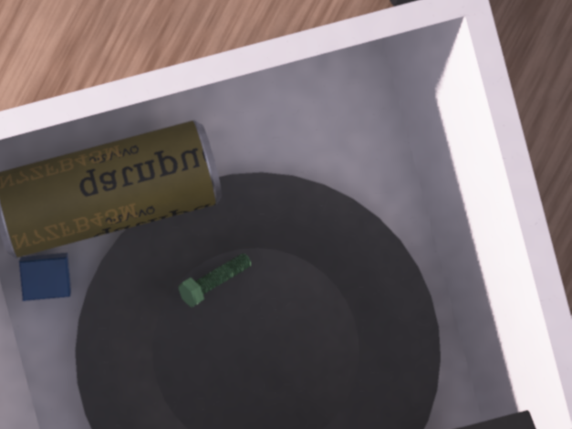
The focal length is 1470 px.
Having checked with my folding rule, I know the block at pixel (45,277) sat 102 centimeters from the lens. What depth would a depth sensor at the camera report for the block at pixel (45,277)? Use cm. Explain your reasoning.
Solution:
Depth = 102.0 cm, as given
Answer: 102.0 cm
